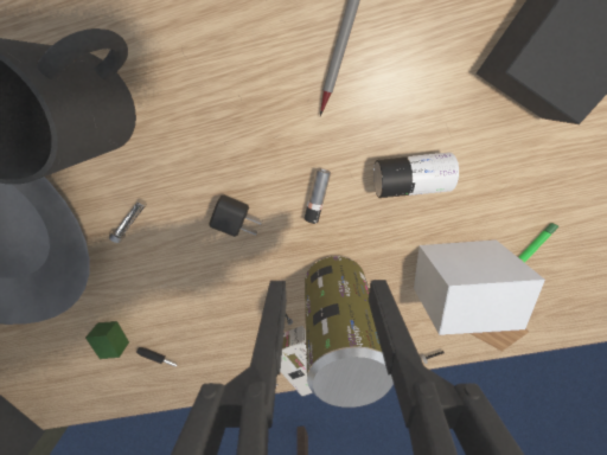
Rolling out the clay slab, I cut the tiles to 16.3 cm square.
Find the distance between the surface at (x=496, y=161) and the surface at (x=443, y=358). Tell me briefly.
My estimate is 26.5 cm.

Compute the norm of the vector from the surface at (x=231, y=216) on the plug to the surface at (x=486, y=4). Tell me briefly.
Straight line: 25.1 cm.

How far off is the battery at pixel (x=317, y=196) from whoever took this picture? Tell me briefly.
Roughly 25.2 cm.

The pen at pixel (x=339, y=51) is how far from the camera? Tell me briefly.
The depth is 20.6 cm.

